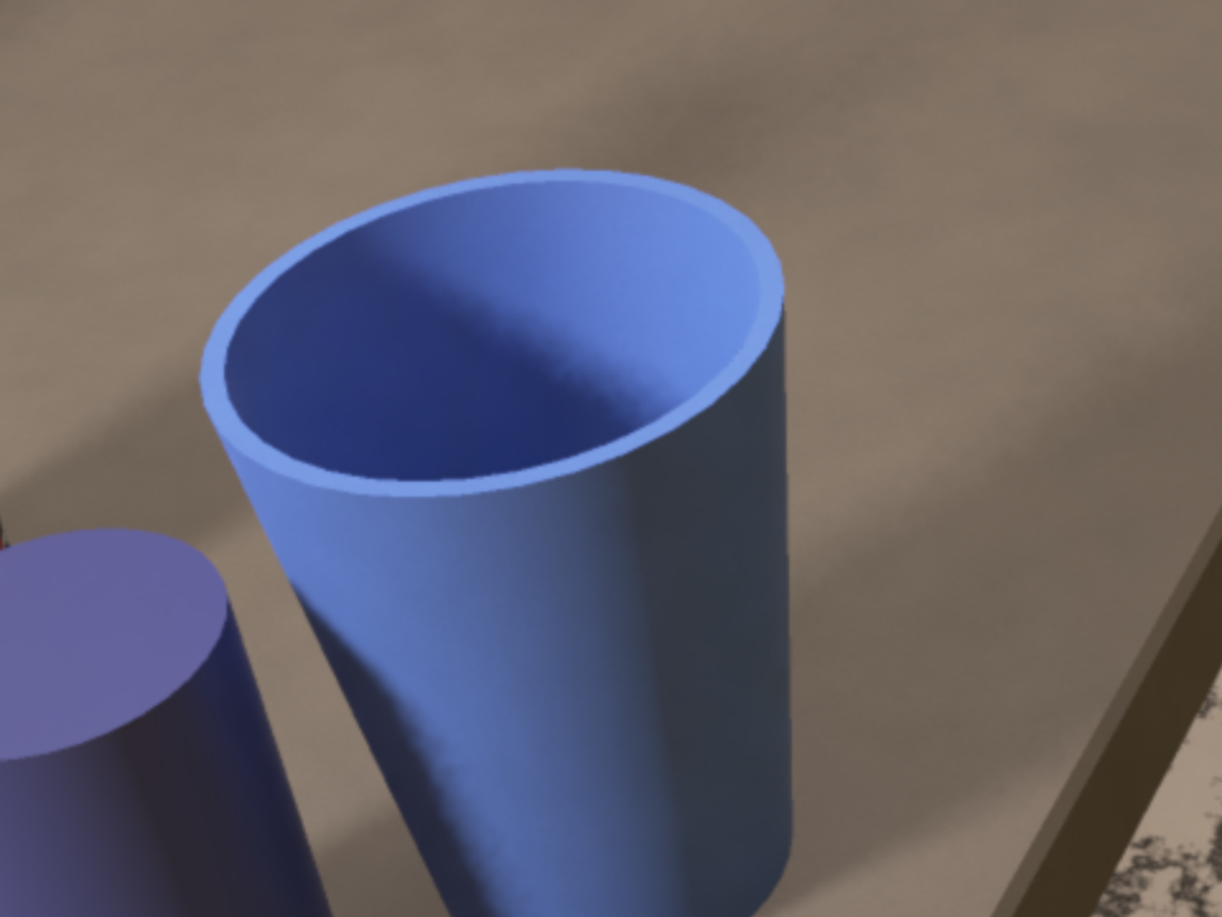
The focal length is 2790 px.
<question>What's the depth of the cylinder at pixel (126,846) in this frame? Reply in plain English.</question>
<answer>341 mm from the camera.</answer>
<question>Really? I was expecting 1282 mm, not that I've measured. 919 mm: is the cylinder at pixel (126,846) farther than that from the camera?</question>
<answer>no</answer>
